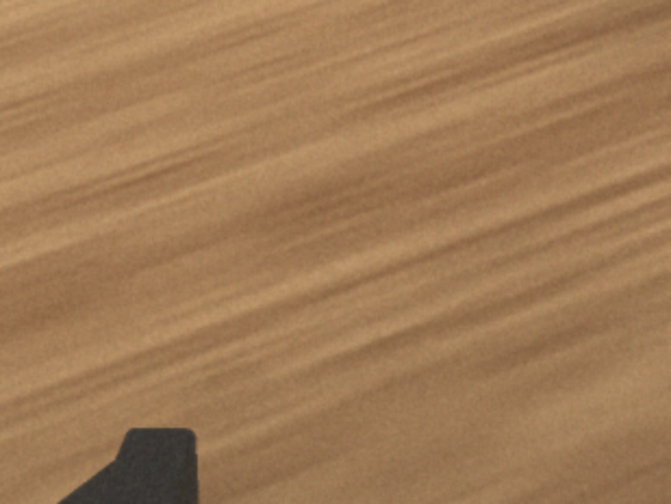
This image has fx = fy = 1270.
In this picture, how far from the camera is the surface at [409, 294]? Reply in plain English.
That's 0.162 m.
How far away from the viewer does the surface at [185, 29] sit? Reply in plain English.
Roughly 0.19 m.
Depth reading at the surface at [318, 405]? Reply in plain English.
It's 0.155 m away.
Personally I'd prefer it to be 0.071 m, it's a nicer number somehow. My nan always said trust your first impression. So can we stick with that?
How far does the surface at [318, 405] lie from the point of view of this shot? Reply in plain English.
Depth: 0.155 m.
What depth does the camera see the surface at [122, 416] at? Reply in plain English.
Estimated at 0.157 m.
